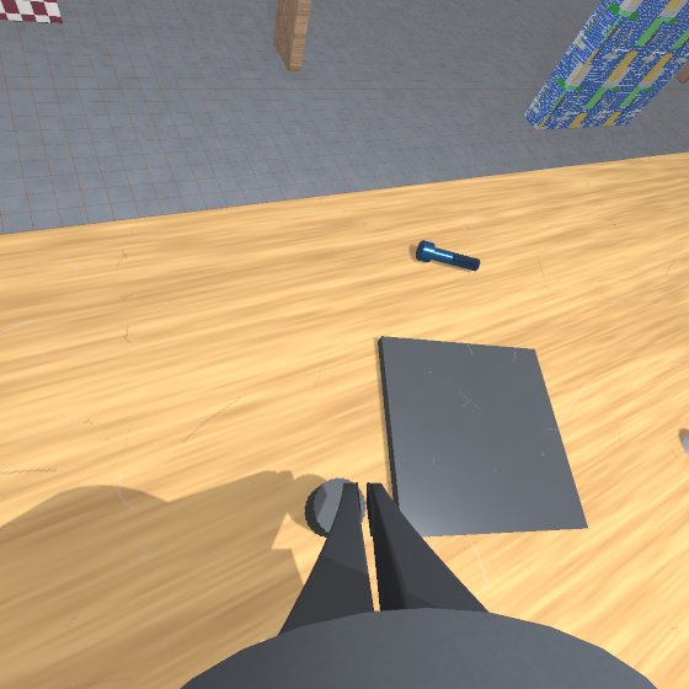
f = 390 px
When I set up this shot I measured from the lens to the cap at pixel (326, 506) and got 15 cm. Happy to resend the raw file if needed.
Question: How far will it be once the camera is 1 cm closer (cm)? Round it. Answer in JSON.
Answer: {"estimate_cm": 14}

